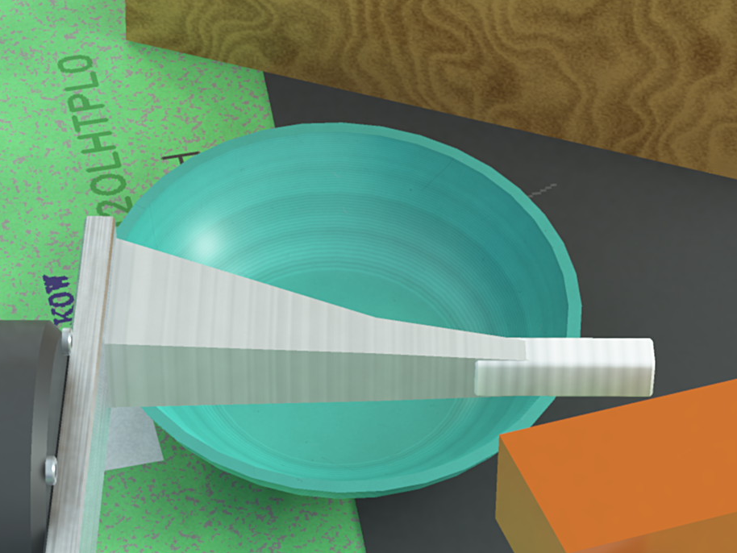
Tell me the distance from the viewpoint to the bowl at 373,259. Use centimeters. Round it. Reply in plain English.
It's 71 cm away.
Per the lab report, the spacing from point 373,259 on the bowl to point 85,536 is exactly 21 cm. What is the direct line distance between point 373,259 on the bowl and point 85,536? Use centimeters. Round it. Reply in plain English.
According to the information above, 21 cm.
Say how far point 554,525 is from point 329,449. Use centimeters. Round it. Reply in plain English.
I get 17 cm.
